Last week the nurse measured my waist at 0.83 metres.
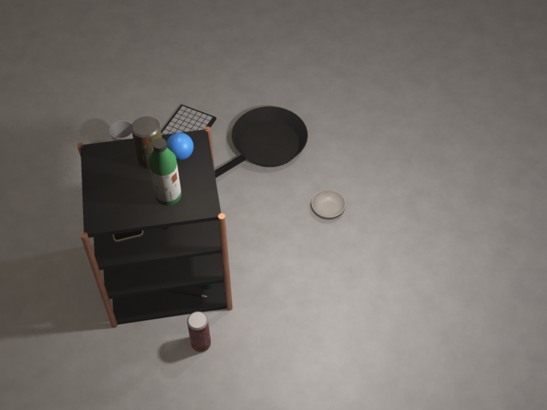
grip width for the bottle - 0.06 metres
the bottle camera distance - 1.77 metres
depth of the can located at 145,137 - 1.83 metres
